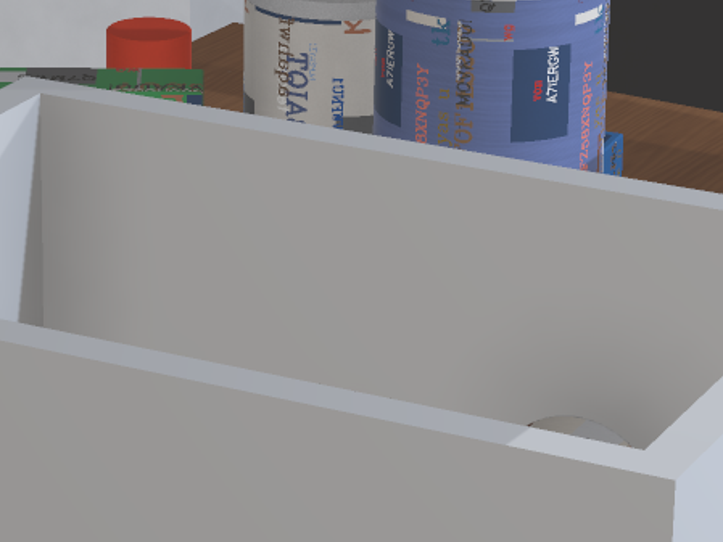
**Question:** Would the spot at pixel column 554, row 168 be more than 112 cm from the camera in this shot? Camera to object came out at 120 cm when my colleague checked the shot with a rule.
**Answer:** Yes.

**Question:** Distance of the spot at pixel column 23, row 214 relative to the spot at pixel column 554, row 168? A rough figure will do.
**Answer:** Straight line: 20 cm.

